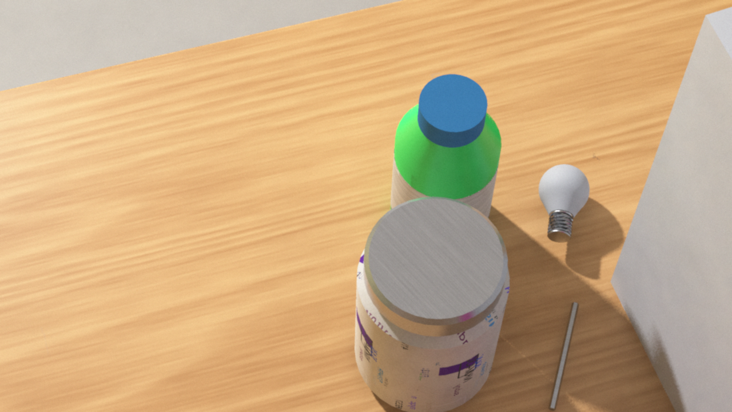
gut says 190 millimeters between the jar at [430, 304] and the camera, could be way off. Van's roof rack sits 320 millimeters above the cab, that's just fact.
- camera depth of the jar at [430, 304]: 637 millimeters
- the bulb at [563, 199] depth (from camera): 753 millimeters
